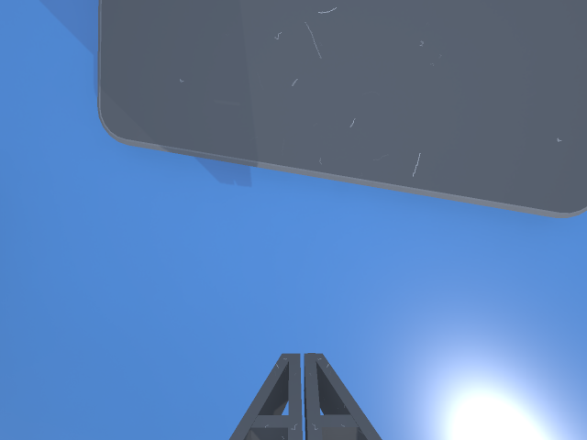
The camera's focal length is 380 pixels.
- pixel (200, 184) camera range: 5 in
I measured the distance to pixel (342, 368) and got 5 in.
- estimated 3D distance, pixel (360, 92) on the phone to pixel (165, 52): 2 in
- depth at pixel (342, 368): 5 in
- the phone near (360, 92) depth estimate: 4 in
